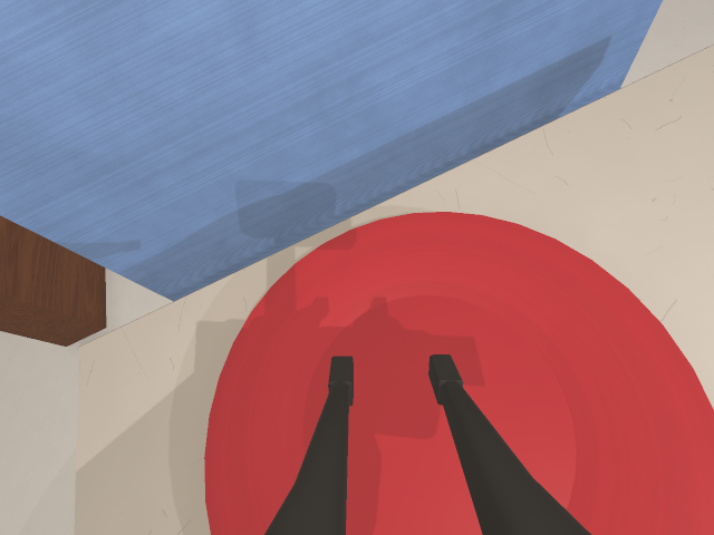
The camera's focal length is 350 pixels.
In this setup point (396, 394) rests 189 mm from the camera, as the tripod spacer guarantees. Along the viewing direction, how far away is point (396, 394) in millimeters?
189
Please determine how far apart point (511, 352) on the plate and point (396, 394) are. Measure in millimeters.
64
